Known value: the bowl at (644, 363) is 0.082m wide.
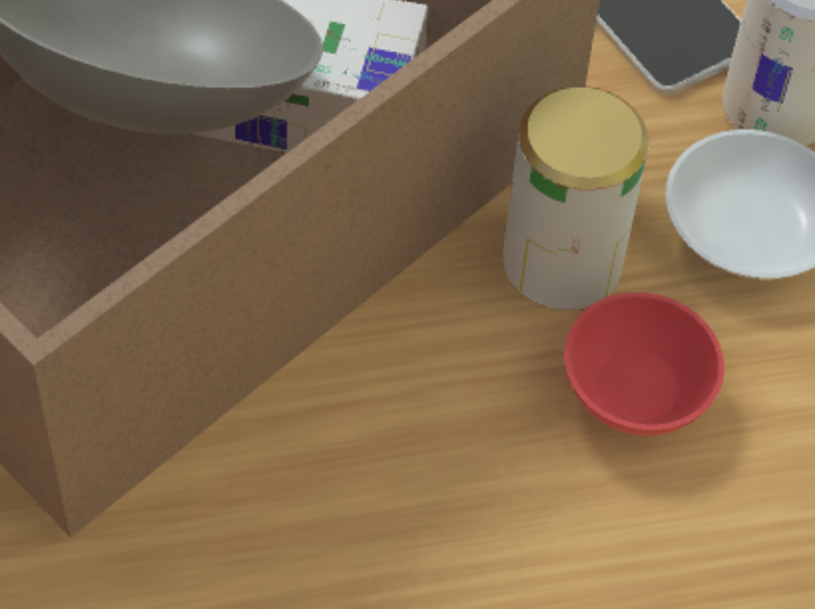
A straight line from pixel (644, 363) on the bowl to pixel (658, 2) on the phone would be 0.257m long.
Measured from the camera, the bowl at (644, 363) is 1.106m away.
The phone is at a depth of 1.257m.
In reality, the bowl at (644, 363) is 0.082m wide.
